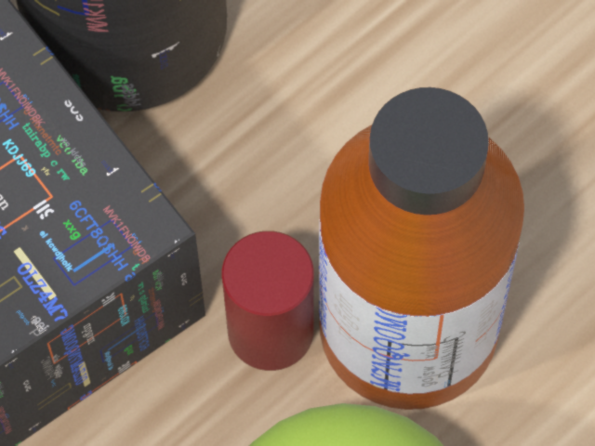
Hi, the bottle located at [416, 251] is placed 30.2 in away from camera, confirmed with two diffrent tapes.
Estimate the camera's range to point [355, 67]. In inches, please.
37.6

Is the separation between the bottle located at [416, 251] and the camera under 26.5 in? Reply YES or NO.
NO

